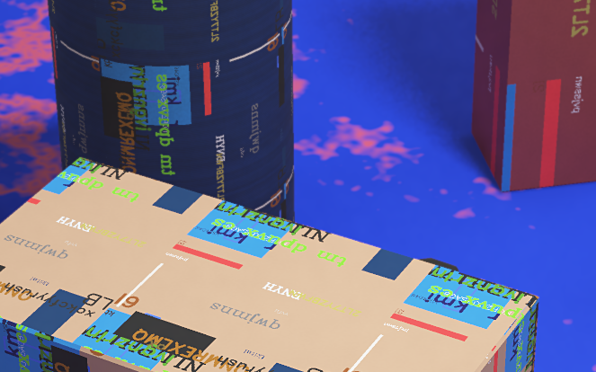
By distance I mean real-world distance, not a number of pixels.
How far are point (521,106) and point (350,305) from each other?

around 18 centimeters

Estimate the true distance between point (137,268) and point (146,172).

around 9 centimeters

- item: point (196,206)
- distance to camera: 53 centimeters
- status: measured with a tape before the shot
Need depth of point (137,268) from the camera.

around 51 centimeters

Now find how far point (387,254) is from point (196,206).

around 5 centimeters

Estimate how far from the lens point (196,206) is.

53 centimeters

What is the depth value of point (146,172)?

around 59 centimeters

